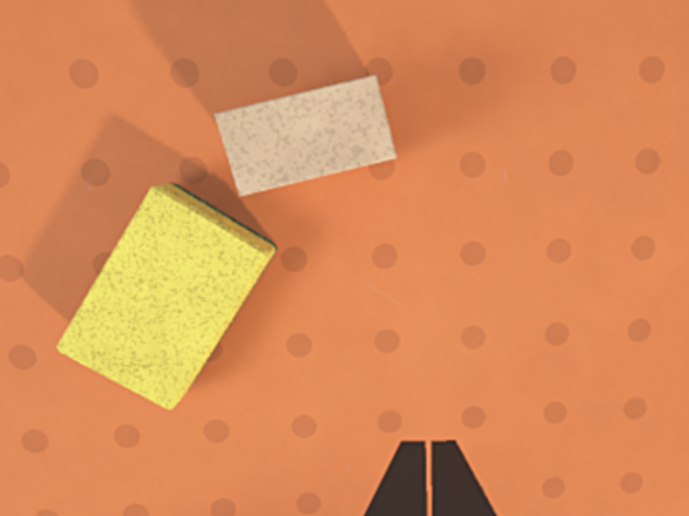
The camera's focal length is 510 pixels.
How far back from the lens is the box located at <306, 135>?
25.7 cm

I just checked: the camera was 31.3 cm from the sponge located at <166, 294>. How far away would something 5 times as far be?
156.5 cm

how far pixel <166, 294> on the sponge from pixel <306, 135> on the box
12.8 cm

